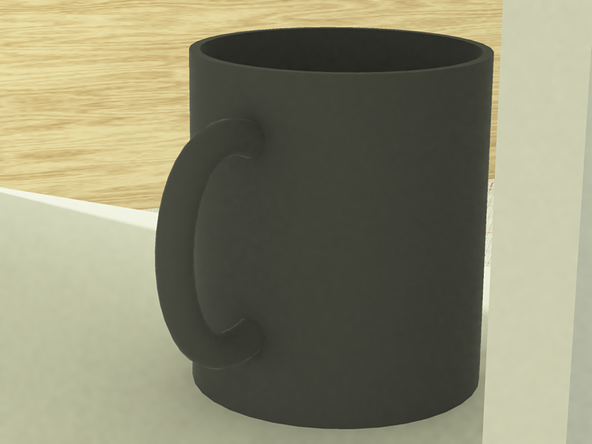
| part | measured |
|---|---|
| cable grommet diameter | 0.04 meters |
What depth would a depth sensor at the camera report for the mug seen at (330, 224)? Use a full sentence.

The camera sees the mug seen at (330, 224) at a depth of 0.39 meters.

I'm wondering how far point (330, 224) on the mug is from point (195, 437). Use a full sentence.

The segment joining point (330, 224) on the mug and point (195, 437) has a length of 0.07 meters.

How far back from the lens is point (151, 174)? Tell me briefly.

Point (151, 174) has a depth from the camera of 4.33 meters.

